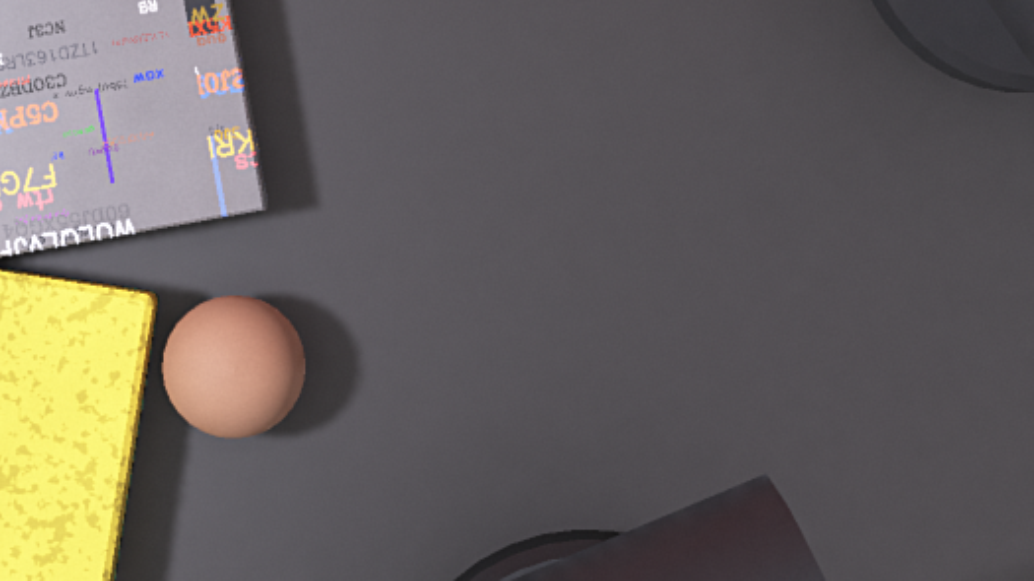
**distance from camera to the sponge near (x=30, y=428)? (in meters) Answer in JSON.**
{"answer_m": 0.966}

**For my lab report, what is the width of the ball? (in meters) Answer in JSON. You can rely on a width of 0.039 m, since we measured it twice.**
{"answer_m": 0.039}

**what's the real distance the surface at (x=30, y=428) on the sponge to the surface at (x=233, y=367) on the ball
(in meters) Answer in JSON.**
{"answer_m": 0.06}

